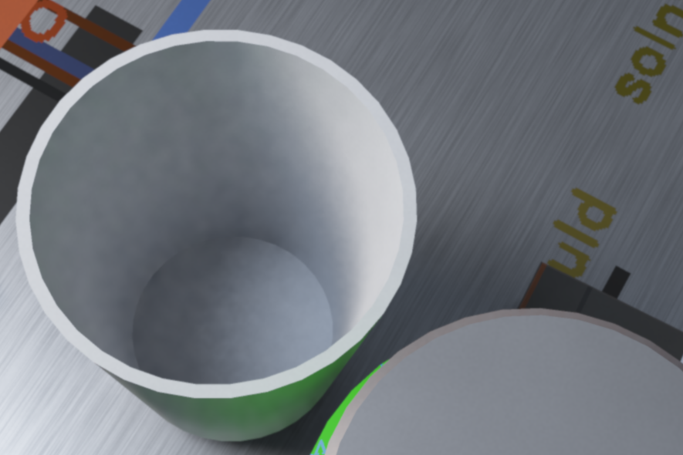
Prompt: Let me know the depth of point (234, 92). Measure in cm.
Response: 35.5

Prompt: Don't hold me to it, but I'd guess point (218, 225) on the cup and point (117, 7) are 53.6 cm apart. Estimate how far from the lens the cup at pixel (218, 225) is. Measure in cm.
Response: 41.1

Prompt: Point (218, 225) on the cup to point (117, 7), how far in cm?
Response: 8.7

